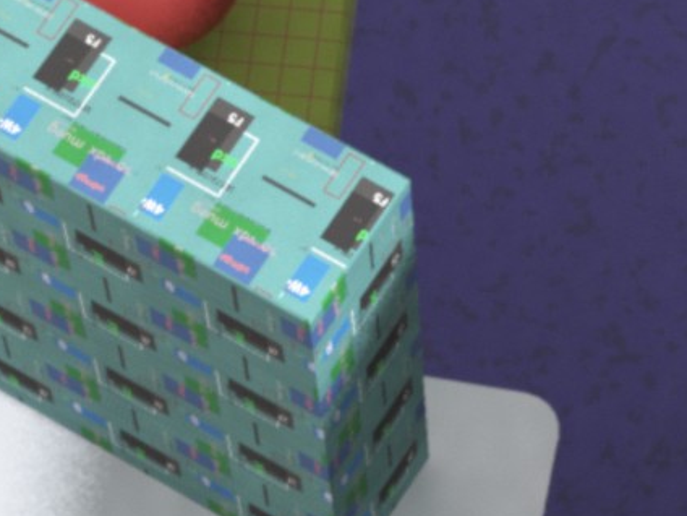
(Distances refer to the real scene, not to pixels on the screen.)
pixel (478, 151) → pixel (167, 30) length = 0.8m.
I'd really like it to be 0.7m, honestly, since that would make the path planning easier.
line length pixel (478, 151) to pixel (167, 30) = 0.8m.
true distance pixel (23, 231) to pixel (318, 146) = 0.1m.
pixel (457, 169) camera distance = 2.4m.
